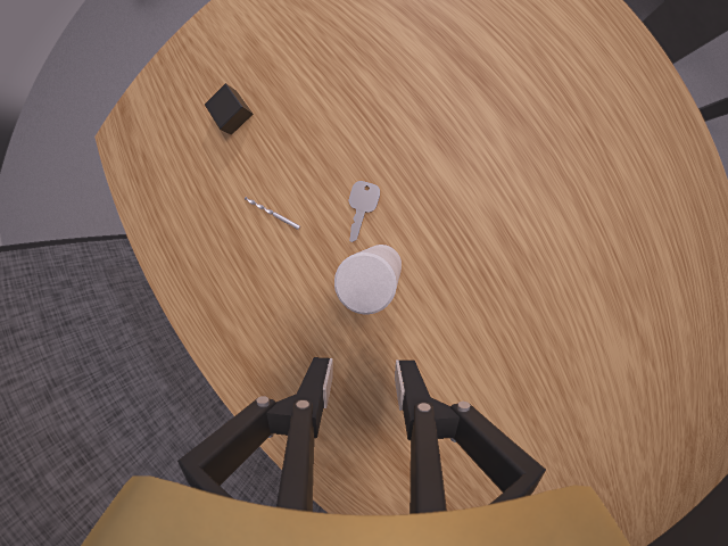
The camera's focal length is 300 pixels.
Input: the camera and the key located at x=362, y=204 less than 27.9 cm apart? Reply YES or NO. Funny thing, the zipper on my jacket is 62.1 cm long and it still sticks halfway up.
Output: YES
